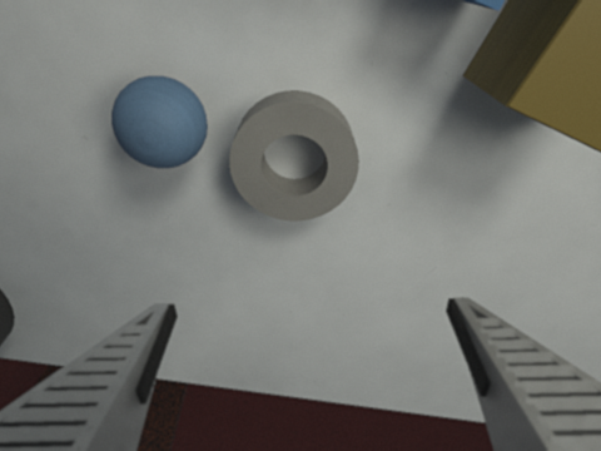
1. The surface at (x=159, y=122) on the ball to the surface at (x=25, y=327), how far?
20.6 centimetres
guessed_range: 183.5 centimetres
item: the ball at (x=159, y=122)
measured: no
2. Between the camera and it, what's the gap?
16.3 centimetres
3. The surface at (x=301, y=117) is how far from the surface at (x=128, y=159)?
9.6 centimetres
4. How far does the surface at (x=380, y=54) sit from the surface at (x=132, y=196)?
14.8 centimetres
